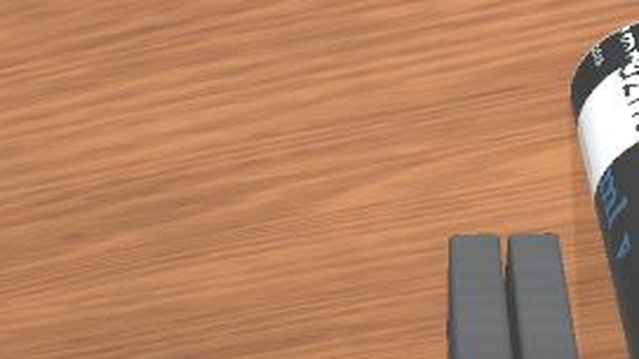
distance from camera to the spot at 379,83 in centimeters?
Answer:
29.9 centimetres
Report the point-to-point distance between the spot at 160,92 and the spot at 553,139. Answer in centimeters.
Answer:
12.9 centimetres
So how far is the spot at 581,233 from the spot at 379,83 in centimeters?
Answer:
10.5 centimetres
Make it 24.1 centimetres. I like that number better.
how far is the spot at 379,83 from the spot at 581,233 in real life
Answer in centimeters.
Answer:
10.5 centimetres
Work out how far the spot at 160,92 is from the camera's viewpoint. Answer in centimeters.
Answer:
30.6 centimetres
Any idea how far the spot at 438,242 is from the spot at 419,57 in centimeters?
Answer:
8.9 centimetres
